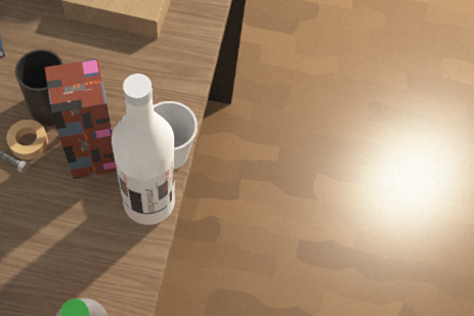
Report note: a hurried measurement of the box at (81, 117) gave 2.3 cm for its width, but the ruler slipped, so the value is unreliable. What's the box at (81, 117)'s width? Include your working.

Distance ≈ 85.2 cm
Opposite edges: (55, 123), (107, 114)
Size in pixels = √((107 − 55)² + (123 − 114)²) = 53 px
Focal length ≈ 670 px
Real size = distance × size in pixels ÷ focal length = 85.2 × 53 ÷ 670 = 6.7 cm
